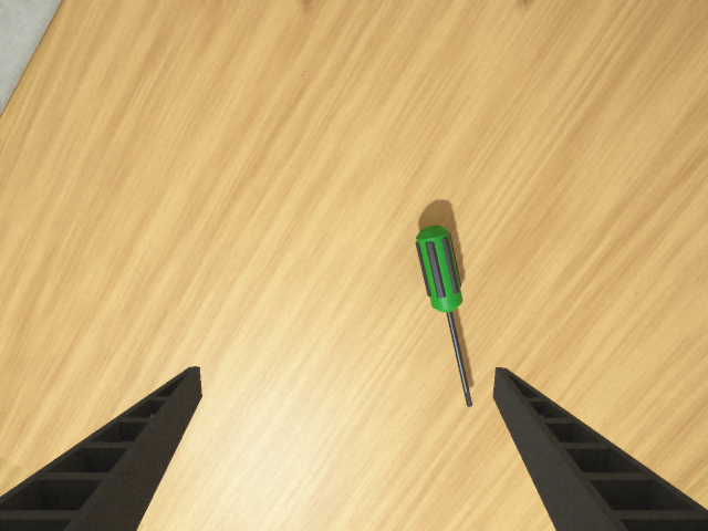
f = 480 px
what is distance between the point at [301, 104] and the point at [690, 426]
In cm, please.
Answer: 29.8
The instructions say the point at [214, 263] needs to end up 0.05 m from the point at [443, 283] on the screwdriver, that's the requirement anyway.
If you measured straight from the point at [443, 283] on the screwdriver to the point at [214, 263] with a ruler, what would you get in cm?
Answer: 12.2
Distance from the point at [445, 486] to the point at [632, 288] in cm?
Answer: 16.3
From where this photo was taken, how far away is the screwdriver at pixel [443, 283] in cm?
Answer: 24.8
